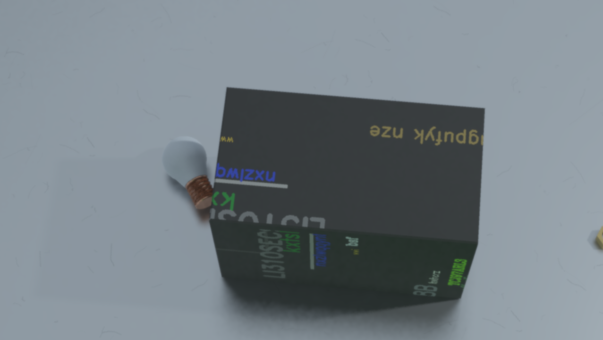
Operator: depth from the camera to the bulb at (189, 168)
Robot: about 63.8 cm
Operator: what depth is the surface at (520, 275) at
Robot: about 63.5 cm
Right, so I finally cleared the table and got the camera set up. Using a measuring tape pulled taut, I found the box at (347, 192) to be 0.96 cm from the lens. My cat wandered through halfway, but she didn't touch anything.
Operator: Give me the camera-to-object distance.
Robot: 0.96 cm can't be right. It looks like about 56.8 cm.
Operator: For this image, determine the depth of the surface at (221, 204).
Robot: about 56.7 cm
